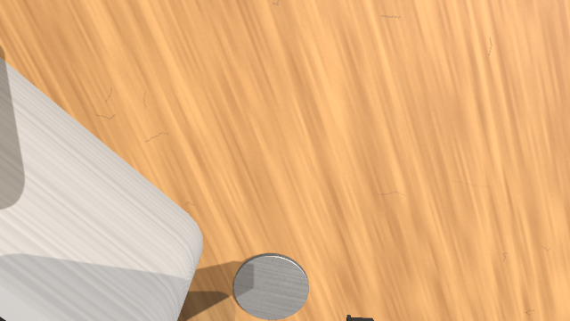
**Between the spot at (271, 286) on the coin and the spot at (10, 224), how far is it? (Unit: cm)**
8.1

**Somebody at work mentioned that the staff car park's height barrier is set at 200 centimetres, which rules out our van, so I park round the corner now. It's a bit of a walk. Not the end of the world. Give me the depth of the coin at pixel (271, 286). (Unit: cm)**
14.7

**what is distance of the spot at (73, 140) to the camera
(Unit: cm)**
12.4

